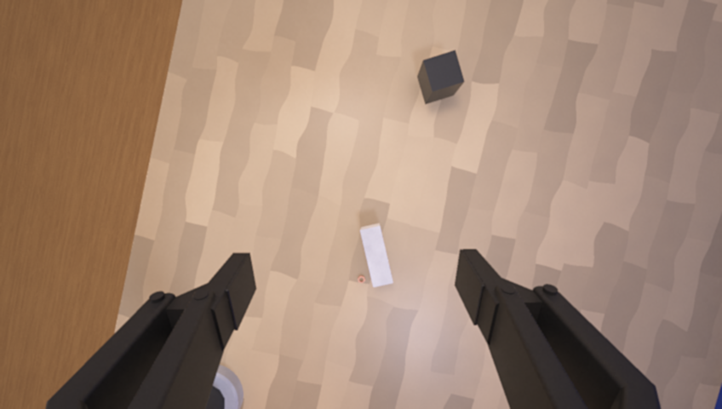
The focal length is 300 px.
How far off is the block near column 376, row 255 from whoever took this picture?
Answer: 0.391 meters
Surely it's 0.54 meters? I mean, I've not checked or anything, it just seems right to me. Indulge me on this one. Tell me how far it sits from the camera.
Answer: 0.391 meters
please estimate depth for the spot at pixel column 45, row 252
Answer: 1.37 meters
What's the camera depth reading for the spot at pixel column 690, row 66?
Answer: 0.403 meters
